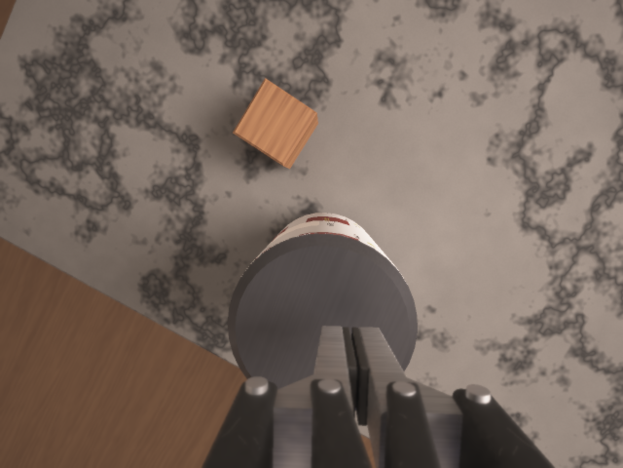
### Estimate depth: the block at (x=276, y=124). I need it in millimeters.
199 mm

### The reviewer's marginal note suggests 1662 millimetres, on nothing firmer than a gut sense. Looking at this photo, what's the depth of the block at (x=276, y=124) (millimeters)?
199 mm

